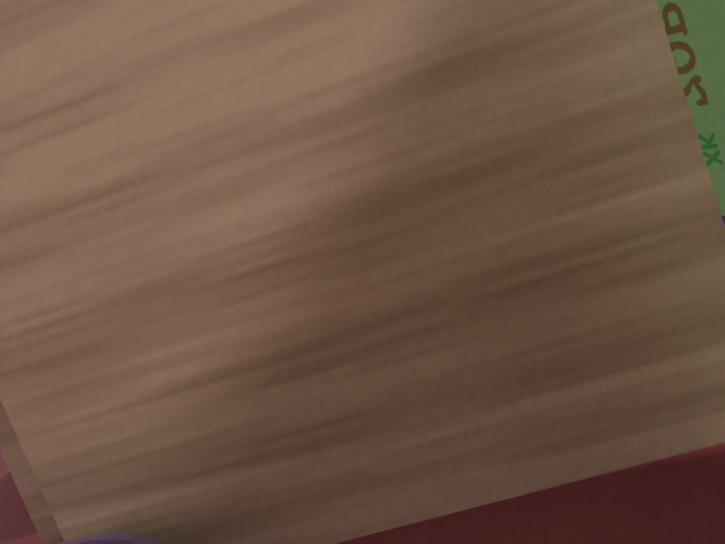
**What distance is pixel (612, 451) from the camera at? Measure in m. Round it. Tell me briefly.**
About 0.27 m.

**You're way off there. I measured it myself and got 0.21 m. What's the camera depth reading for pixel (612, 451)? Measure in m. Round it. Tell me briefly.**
0.21 m from the camera.

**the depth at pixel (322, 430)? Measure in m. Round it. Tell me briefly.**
Depth: 0.22 m.

